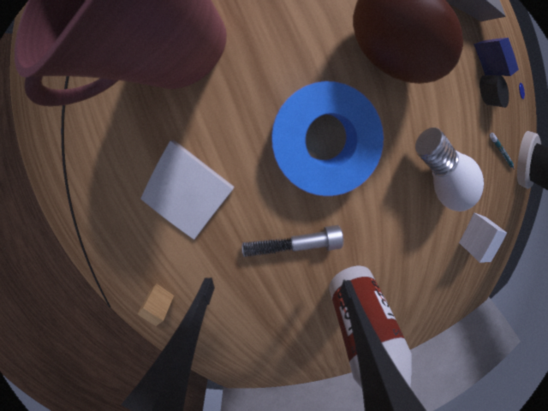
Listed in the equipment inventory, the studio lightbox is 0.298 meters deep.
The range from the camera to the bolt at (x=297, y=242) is 0.142 meters.
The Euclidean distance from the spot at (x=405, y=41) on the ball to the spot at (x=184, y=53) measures 0.1 meters.
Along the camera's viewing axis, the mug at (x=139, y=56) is 0.045 meters out.
